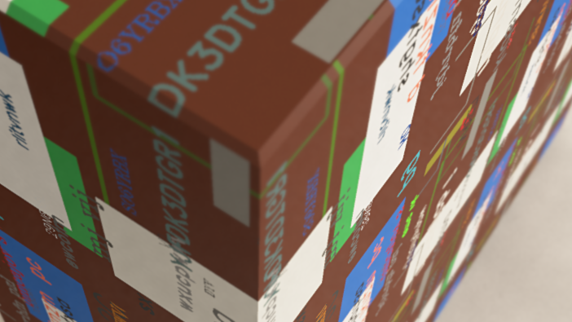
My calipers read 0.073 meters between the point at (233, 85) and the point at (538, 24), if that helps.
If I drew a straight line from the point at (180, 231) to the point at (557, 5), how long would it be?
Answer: 0.075 meters
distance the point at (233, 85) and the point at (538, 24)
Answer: 0.073 meters
